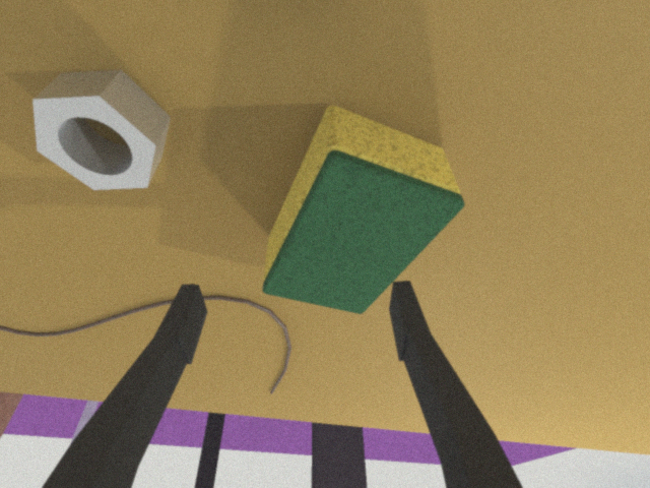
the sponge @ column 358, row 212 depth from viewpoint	13.6 cm
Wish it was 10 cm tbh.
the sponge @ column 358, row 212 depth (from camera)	13.6 cm
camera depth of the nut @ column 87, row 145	14.4 cm
